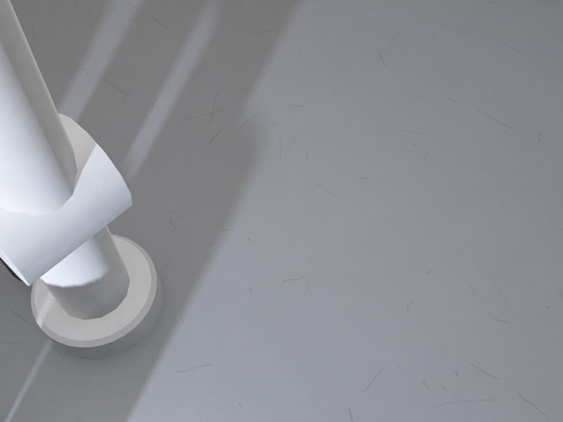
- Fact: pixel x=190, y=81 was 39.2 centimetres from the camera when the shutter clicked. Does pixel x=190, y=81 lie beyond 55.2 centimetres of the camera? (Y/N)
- N
